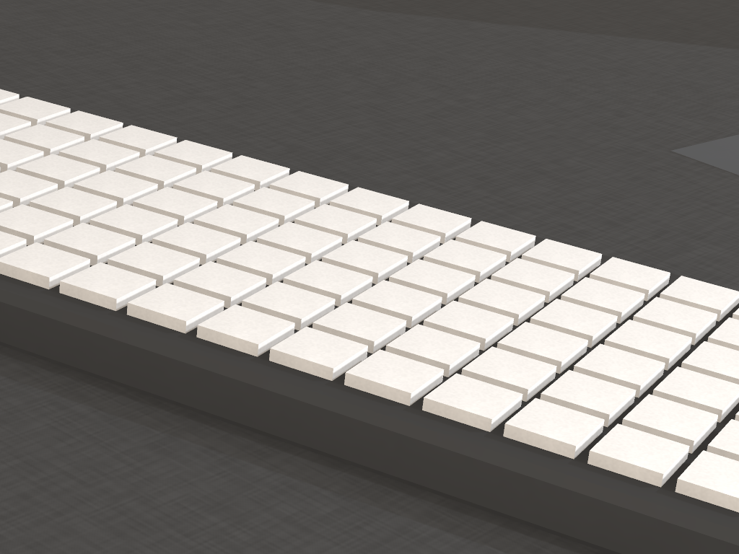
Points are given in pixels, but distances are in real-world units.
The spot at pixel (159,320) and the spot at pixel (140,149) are 11.8 cm apart.
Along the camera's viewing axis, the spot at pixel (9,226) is 46.8 cm out.
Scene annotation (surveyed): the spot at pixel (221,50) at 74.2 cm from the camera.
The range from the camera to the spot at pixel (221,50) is 74.2 cm.
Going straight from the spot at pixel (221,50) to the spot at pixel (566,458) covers 37.3 cm.
